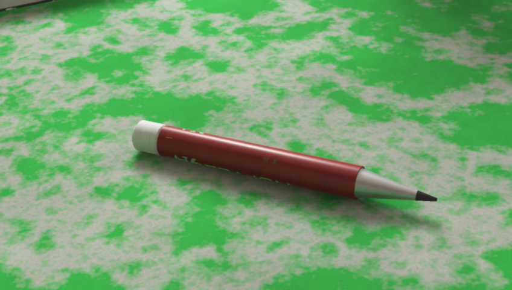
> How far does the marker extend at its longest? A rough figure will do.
Approx. 13 cm
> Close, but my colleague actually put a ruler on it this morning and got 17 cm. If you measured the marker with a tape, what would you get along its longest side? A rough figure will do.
17 cm
